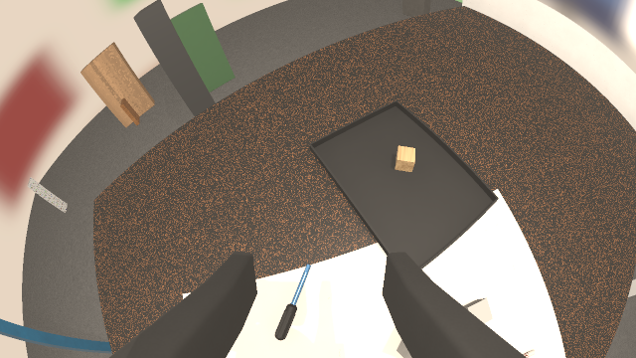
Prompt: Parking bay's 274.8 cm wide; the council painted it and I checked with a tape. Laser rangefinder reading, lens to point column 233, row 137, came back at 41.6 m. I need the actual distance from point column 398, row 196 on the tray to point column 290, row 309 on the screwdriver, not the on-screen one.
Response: 19.7 cm

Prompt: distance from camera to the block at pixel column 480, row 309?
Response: 18.5 cm

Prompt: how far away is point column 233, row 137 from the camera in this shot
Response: It looks closer to 41.6 cm, so I'd double-check that 41.6 m.

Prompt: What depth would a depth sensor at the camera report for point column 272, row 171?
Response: 35.9 cm

